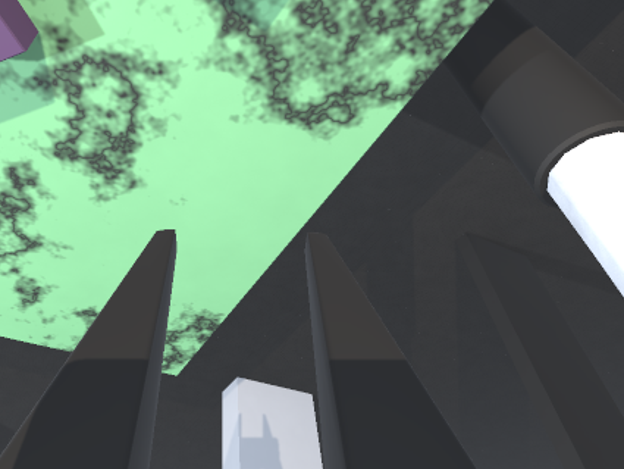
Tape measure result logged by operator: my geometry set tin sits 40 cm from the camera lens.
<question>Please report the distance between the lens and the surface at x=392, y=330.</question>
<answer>191 cm</answer>
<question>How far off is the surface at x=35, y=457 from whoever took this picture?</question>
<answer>8 cm</answer>
